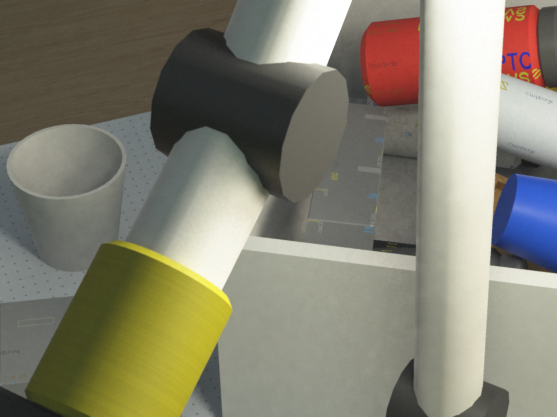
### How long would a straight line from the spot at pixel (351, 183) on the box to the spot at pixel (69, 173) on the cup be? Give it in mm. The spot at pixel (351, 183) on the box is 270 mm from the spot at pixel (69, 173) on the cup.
270 millimetres.

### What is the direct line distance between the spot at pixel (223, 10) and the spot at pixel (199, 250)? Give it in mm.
2063 millimetres.

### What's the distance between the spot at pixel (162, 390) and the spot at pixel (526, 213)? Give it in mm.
531 millimetres.

